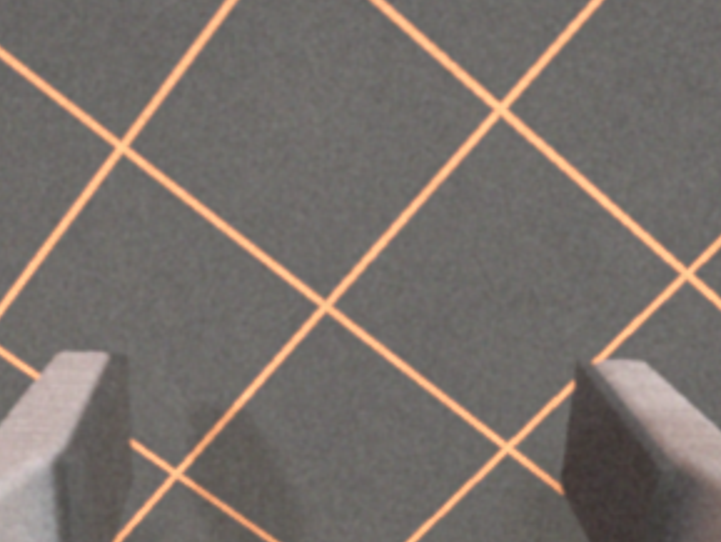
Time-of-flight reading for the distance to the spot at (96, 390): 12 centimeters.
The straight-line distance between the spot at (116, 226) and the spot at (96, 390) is 5.7 centimeters.
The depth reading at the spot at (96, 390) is 12 centimeters.
